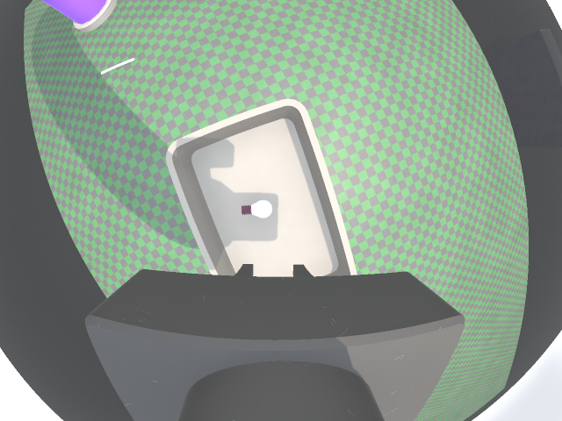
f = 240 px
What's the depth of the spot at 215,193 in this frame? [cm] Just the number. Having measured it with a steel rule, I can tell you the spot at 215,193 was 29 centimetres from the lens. 29
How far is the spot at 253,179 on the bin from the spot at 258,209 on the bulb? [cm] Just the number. 4
